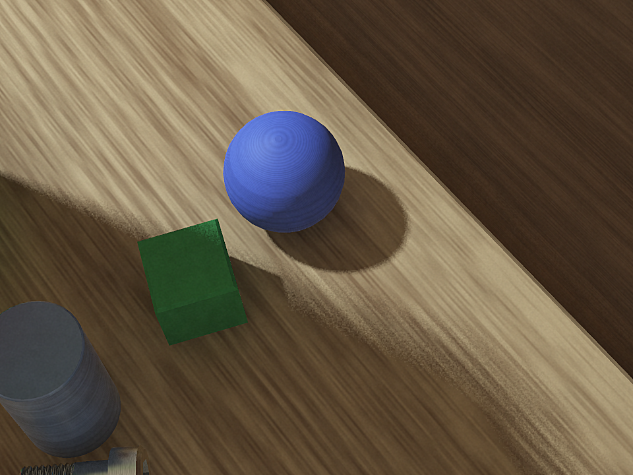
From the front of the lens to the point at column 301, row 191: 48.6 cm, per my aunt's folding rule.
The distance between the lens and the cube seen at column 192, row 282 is 47.8 cm.
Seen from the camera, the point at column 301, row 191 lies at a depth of 48.6 cm.
